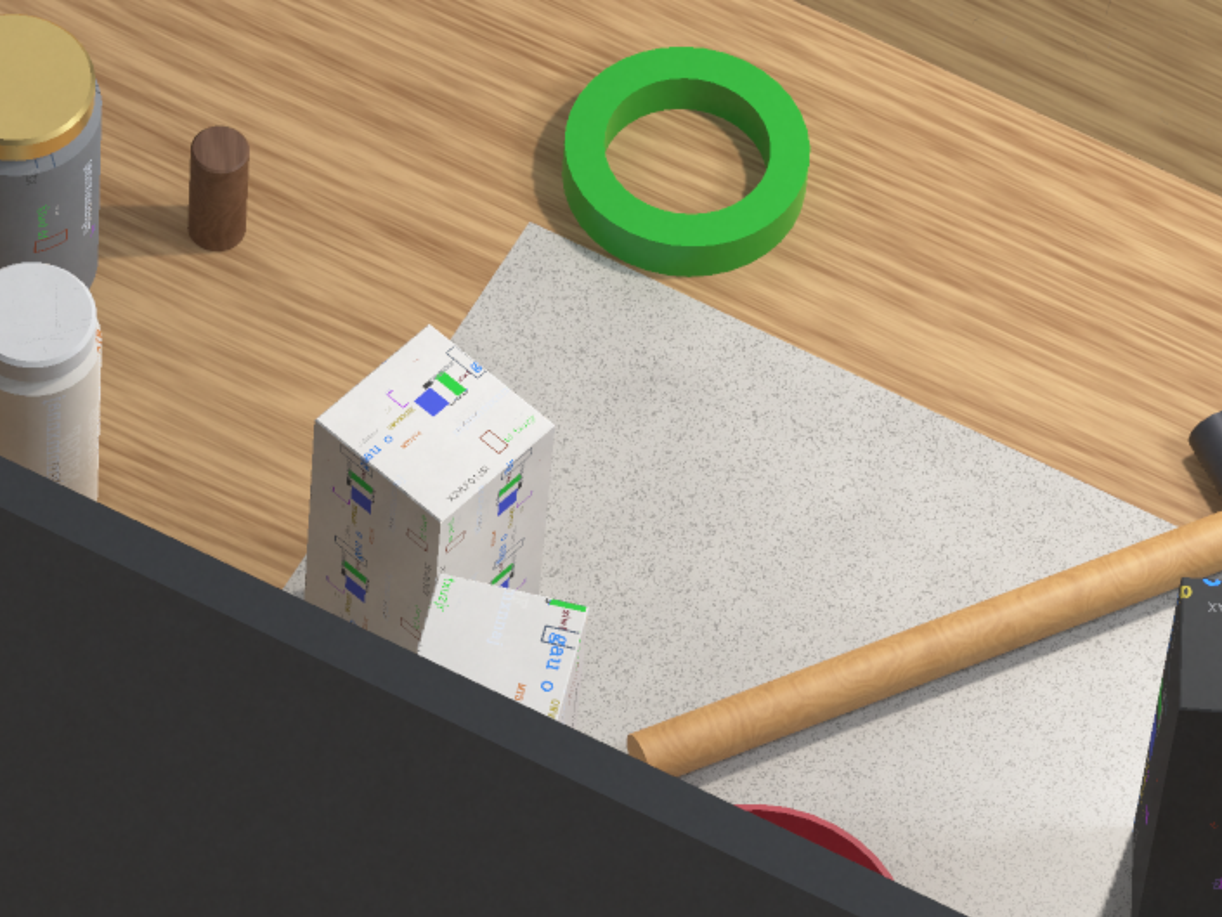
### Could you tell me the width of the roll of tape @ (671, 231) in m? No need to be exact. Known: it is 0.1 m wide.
0.1 m

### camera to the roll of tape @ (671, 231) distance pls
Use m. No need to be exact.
about 4 m

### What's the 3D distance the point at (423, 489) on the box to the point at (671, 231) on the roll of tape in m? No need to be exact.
about 0.3 m

